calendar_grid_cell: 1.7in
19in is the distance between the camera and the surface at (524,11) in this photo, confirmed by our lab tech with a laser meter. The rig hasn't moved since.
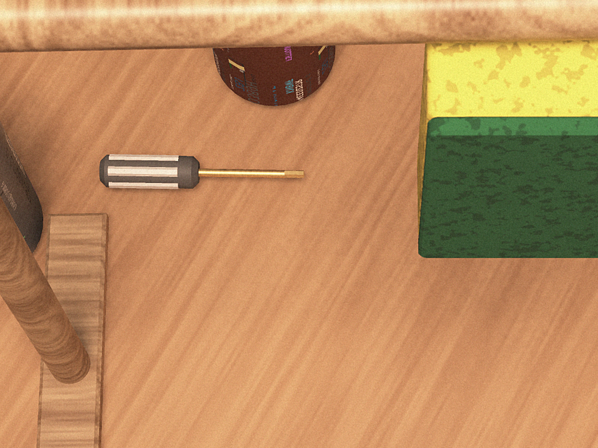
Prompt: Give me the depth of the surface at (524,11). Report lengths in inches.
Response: 19in.

